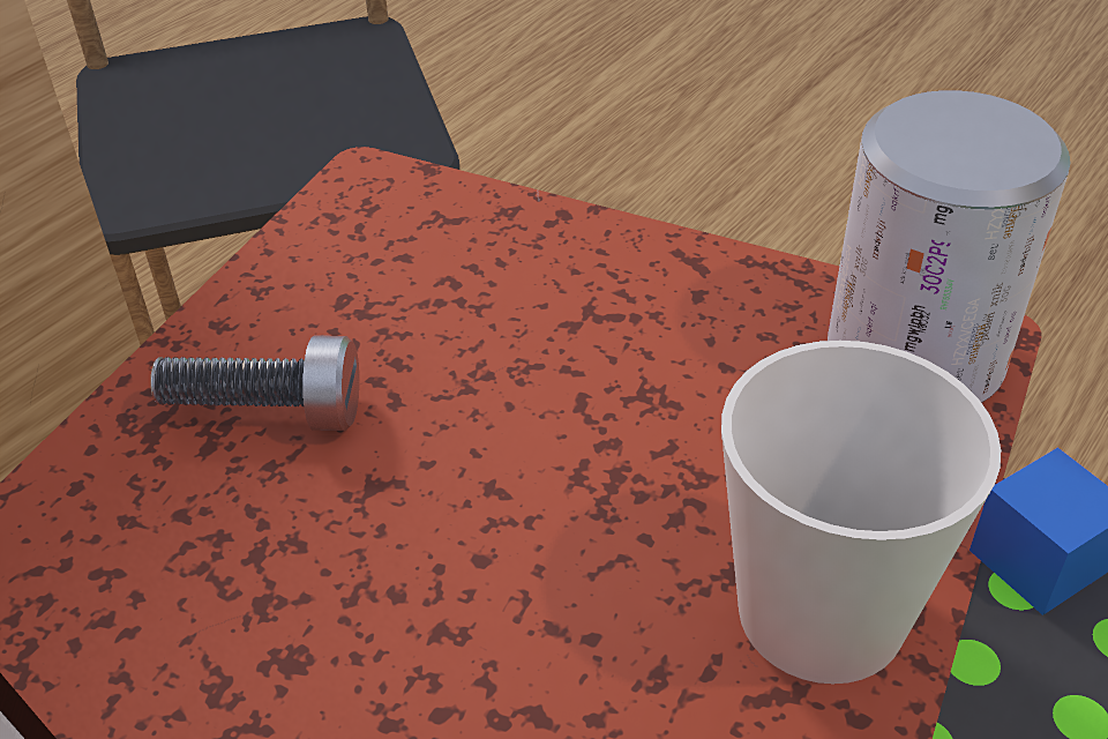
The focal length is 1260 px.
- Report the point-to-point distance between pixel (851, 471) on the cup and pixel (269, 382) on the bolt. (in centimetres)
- 22.6 cm.
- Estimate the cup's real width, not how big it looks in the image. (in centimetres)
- 7.6 cm.
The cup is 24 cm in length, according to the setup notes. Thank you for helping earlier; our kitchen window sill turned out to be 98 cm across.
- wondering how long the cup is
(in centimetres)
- 24 cm.
